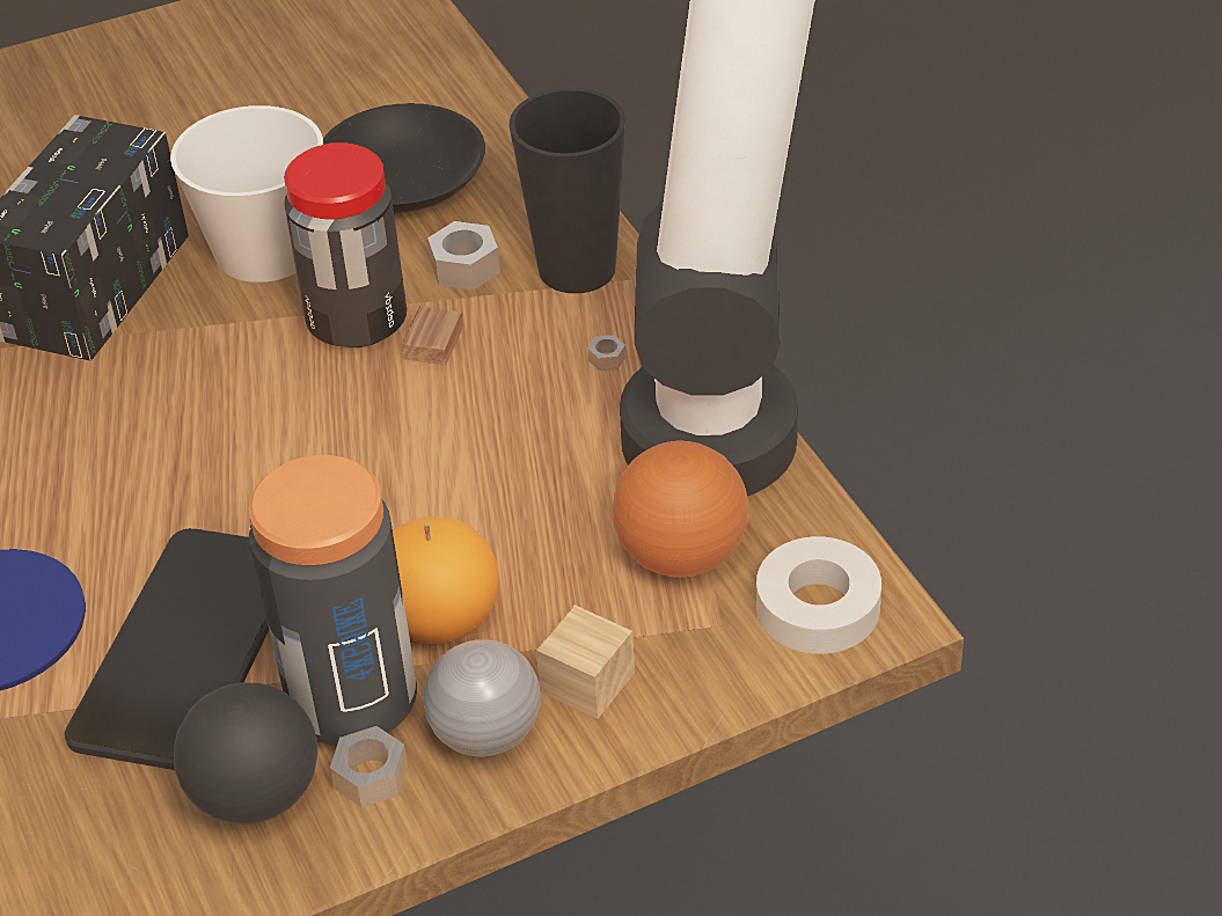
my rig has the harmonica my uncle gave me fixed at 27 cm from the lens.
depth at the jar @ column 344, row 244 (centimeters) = 124
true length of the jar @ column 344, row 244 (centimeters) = 12
